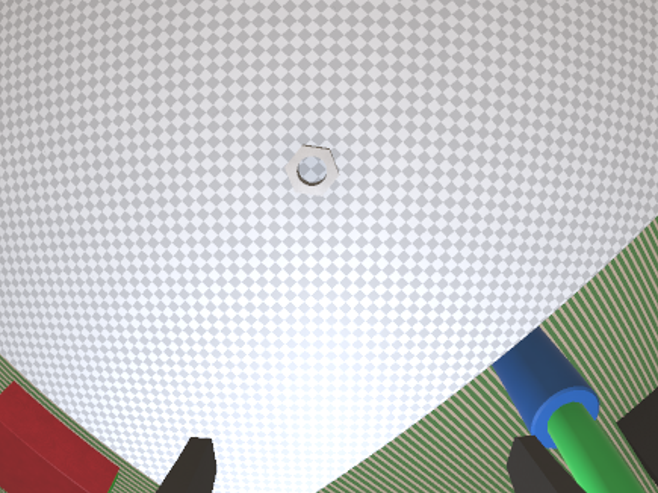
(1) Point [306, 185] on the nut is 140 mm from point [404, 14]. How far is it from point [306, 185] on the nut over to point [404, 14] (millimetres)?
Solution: I get 140 mm.
